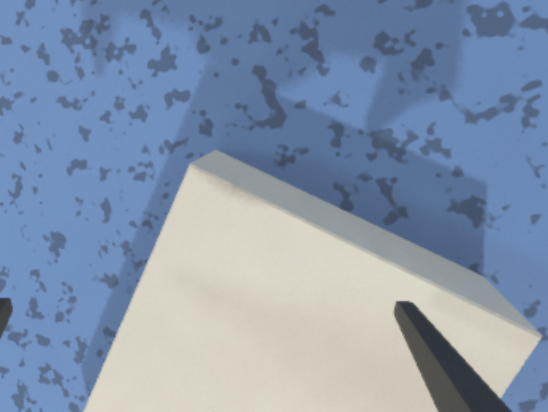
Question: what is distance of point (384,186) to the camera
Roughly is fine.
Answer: Roughly 0.18 m.

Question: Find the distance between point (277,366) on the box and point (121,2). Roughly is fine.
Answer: Roughly 0.16 m.

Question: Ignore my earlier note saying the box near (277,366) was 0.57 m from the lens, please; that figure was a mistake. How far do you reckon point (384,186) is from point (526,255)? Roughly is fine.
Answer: Roughly 0.05 m.

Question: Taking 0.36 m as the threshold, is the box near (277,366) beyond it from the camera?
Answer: No.

